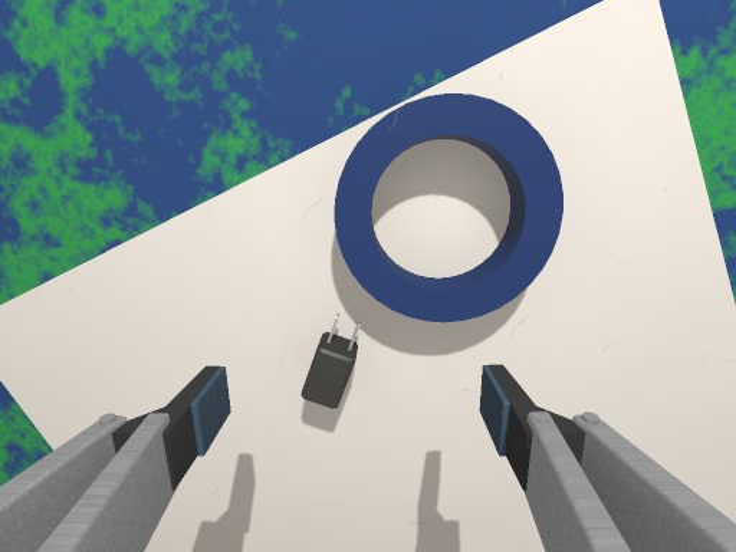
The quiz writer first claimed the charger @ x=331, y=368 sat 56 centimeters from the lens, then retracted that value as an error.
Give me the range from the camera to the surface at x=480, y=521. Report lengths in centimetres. 26.7 centimeters
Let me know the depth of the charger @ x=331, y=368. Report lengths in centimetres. 21.3 centimeters
